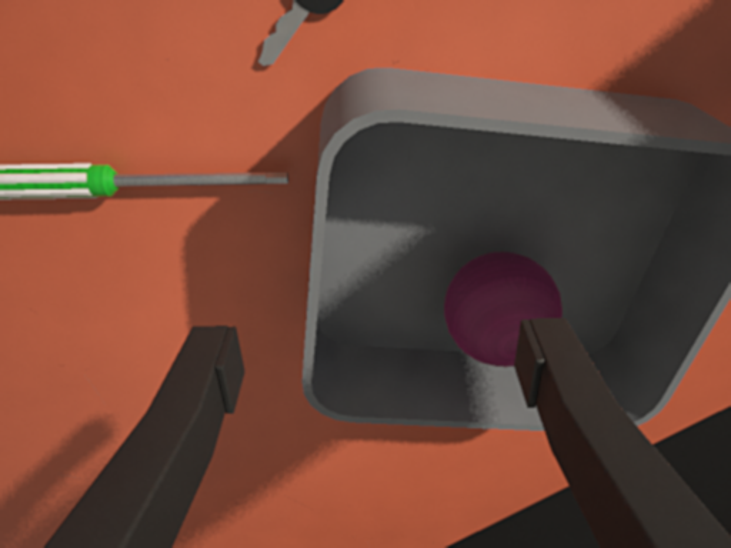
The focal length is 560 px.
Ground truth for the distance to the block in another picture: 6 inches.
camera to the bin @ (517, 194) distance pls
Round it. It's 11 inches away.
